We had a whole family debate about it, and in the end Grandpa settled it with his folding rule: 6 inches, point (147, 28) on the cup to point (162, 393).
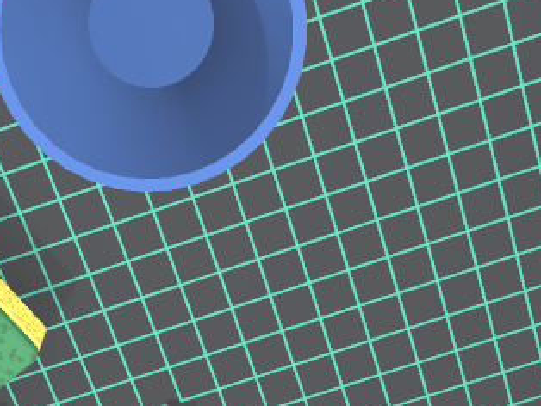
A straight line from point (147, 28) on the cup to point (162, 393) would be 6 inches long.
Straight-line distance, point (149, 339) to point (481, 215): 6 inches.
